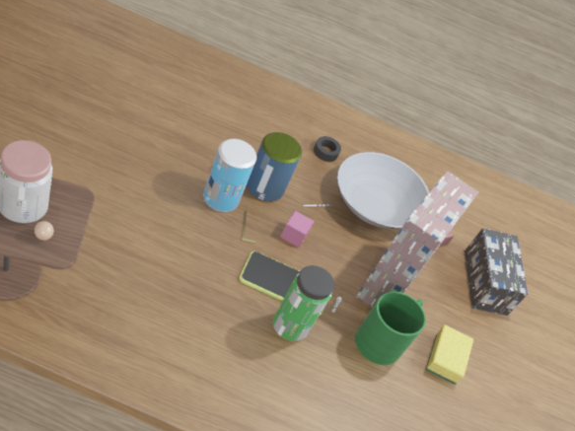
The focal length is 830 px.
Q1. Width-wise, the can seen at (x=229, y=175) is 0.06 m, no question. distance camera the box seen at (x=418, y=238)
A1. 1.21 m

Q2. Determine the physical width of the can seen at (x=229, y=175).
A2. 0.06 m

